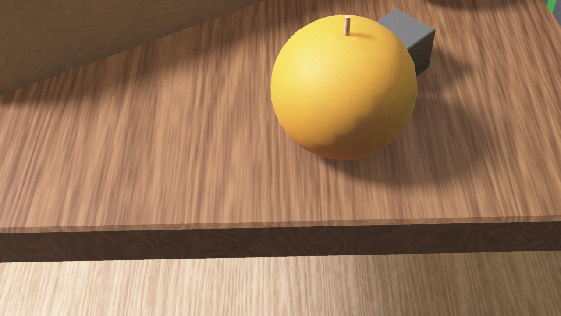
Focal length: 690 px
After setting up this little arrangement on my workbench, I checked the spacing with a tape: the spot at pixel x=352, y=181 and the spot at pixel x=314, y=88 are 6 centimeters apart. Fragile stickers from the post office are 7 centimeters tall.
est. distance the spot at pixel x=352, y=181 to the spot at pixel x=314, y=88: 6 centimeters
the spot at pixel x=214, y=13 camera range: 44 centimeters
